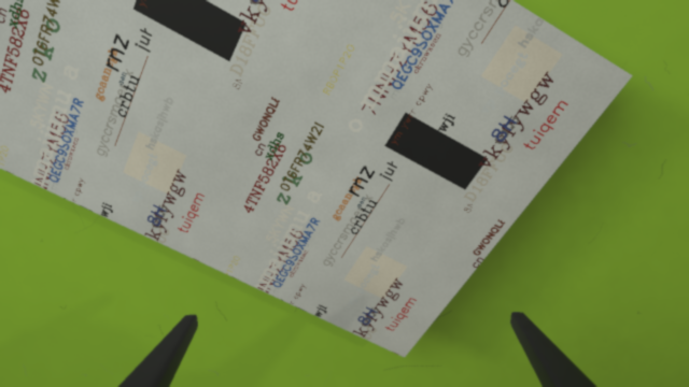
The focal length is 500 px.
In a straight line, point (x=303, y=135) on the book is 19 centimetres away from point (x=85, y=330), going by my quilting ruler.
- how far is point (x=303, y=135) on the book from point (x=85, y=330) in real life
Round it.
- It's 19 centimetres.
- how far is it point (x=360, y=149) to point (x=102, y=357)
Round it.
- 21 centimetres
